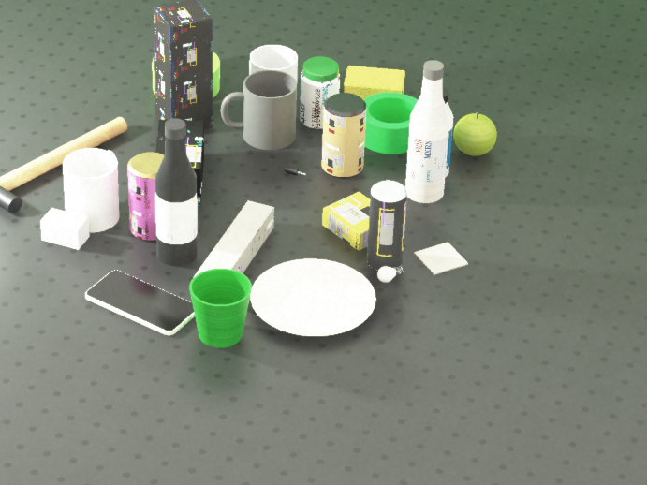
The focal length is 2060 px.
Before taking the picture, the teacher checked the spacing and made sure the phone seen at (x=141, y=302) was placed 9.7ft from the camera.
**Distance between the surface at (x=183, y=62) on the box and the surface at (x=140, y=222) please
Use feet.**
about 1ft

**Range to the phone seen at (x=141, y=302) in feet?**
9.7ft

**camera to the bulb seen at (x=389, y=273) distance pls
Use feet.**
about 9.9ft

